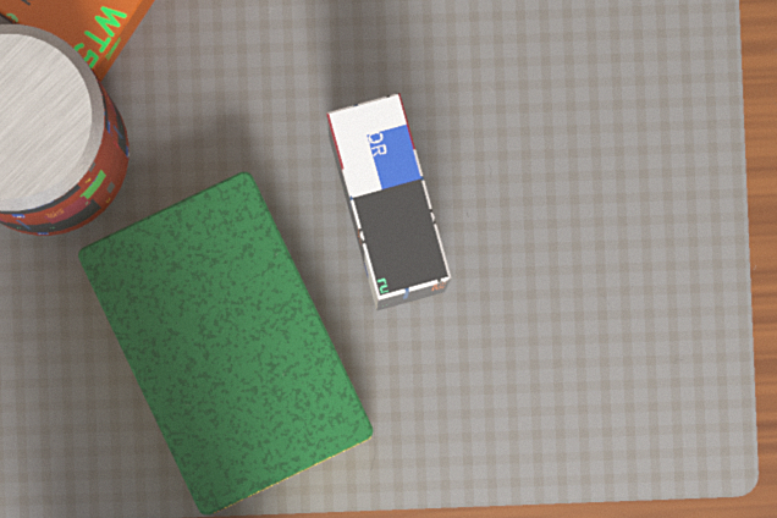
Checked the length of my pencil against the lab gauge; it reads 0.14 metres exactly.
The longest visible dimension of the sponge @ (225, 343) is 0.112 metres.
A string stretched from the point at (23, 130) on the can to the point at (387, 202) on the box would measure 0.135 metres.
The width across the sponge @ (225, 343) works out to 0.072 metres.
